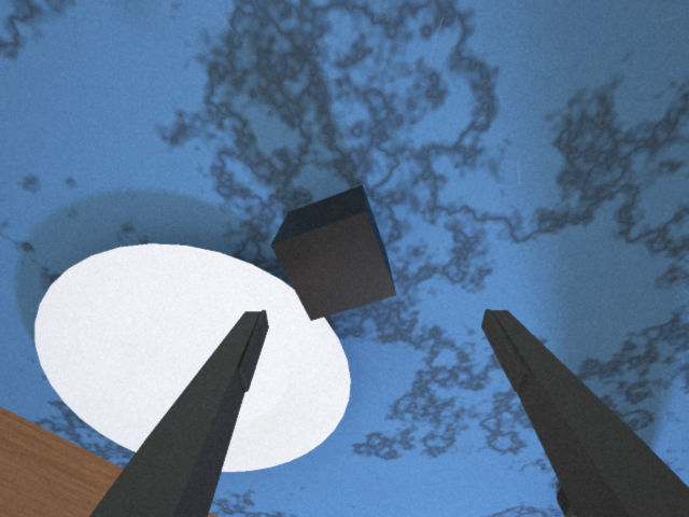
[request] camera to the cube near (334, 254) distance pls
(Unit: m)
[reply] 0.163
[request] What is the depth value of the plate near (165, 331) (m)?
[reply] 0.247
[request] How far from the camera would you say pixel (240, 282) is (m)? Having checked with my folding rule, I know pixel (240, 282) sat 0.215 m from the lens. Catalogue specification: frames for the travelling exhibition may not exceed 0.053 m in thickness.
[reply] 0.215
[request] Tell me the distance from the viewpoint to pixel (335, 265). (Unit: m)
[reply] 0.166
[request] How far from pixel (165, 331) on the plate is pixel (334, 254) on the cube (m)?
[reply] 0.168
